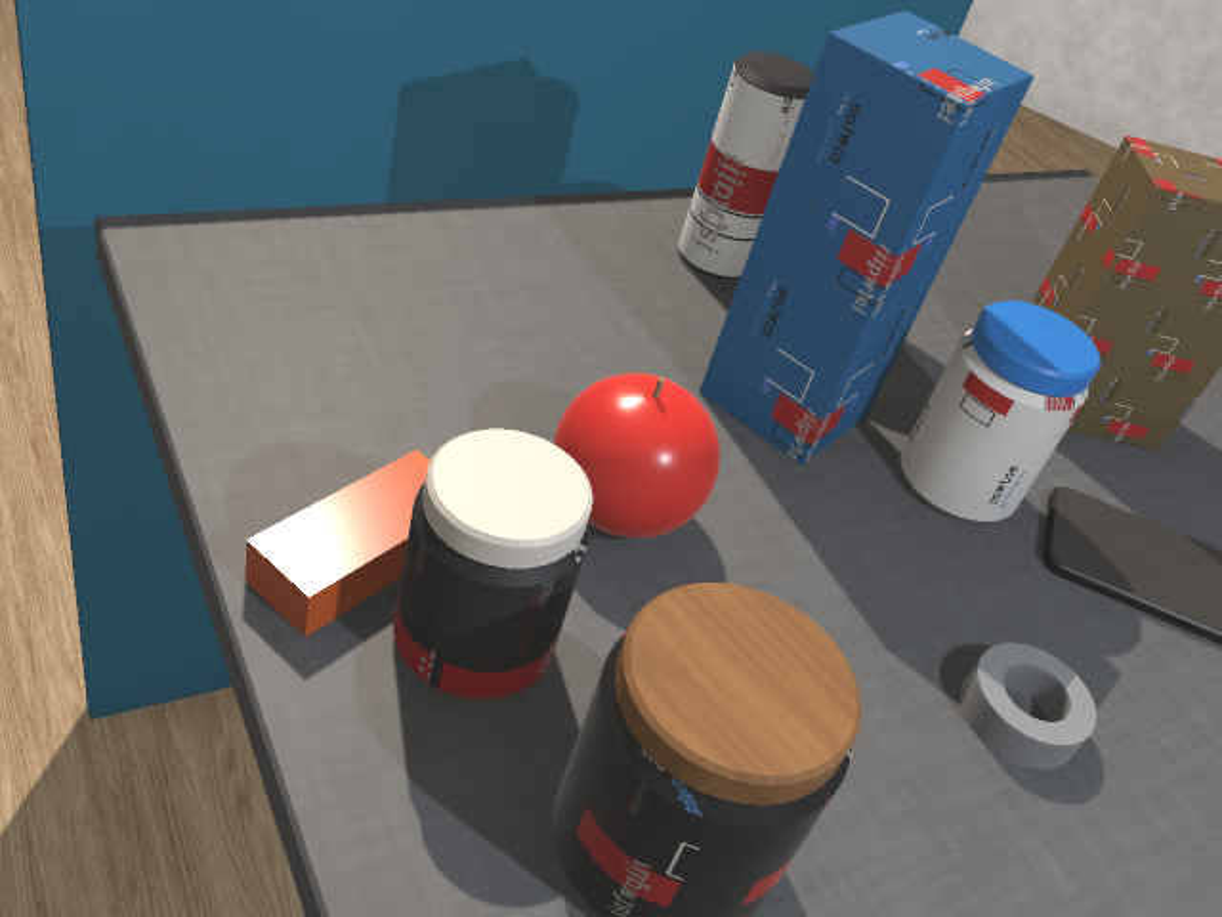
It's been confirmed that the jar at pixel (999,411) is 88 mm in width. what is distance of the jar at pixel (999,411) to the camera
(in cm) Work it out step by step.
True size = 8.8 cm (your figure)
Edge pixels: (940, 380), (1056, 443)
Size in pixels = √((1056 - 940)² + (443 - 380)²) = 132 px
Focal length ≈ 1170 px
Distance = focal length · true size / size in pixels = 1170 · 8.8 / 132 = 78.0 cm
